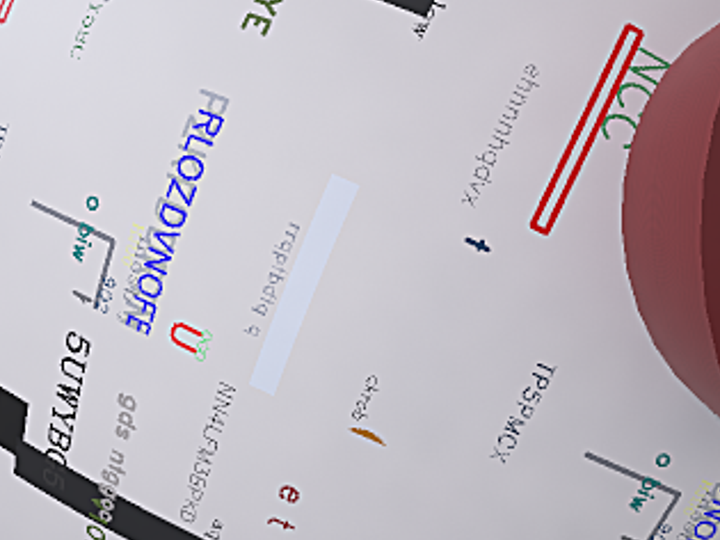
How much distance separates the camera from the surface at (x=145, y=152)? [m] 0.147 m
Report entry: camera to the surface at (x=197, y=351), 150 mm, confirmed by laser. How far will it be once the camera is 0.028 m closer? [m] 0.122 m
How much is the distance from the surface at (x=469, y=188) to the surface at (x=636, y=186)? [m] 0.037 m
